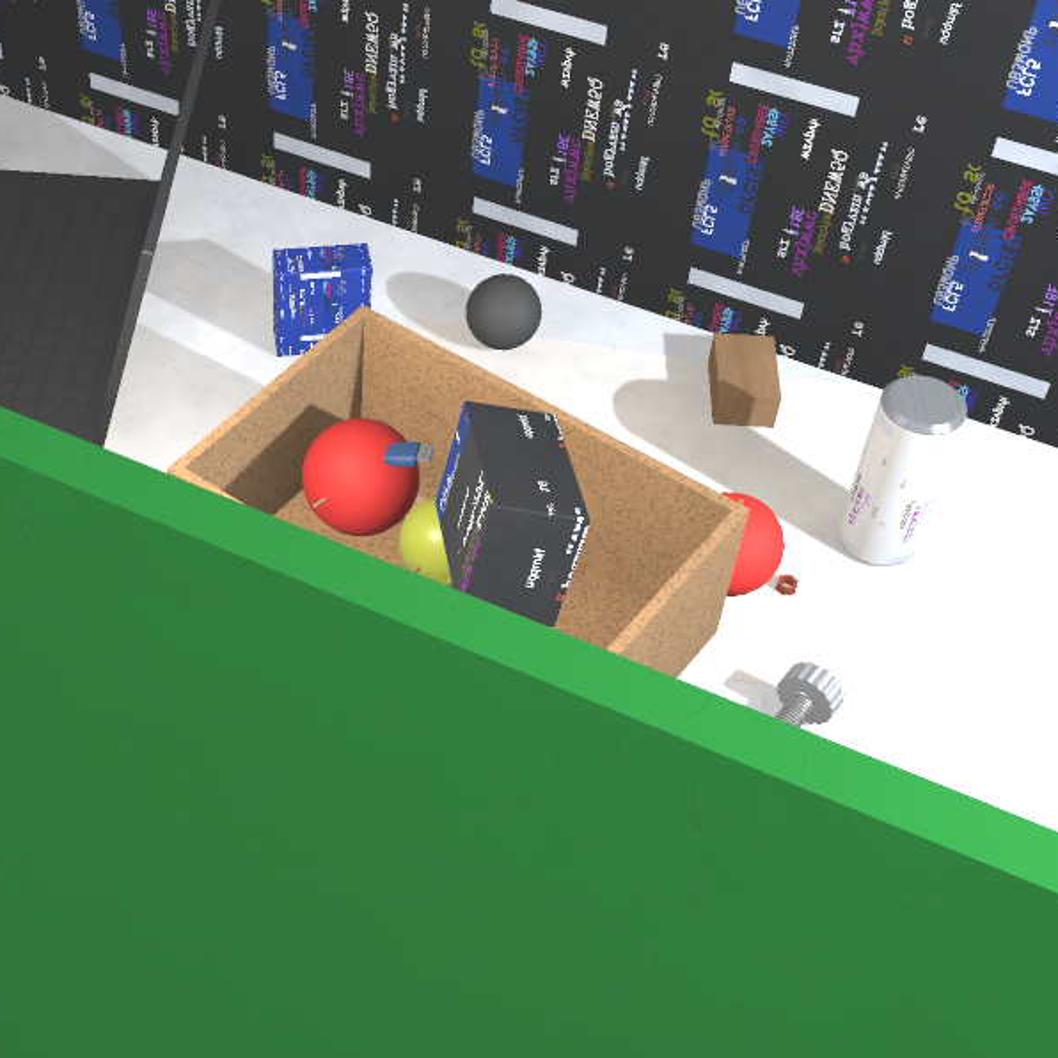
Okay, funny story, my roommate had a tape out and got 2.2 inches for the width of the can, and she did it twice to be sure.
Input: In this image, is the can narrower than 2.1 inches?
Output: no
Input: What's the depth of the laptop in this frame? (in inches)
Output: 63 inches
